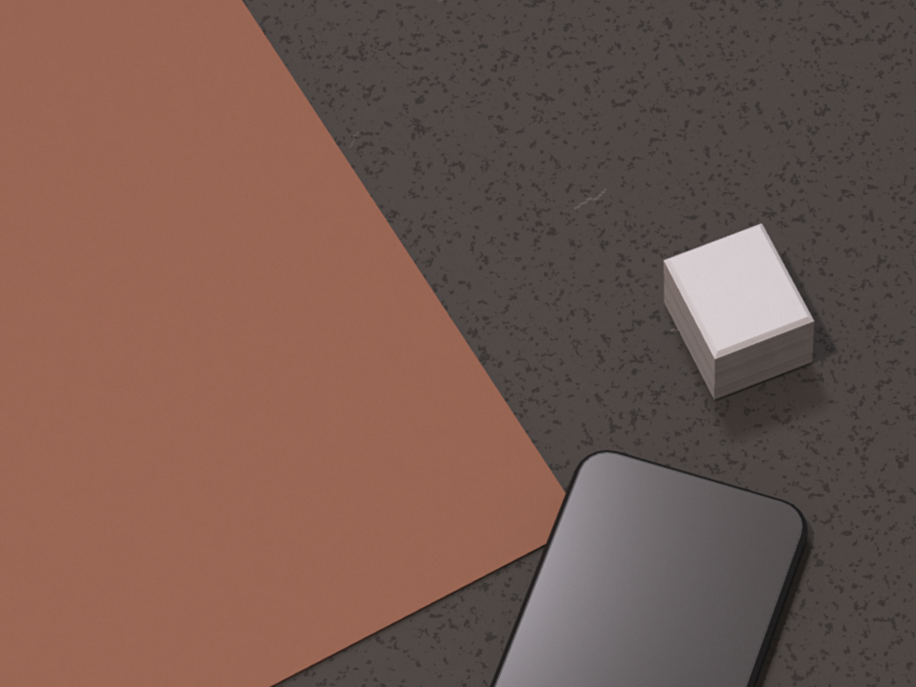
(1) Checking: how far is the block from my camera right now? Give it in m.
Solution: 1.26 m.
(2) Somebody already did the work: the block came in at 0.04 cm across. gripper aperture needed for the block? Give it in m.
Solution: I think there's been a mix-up: it looks like 0.04 m, not 0.04 cm.
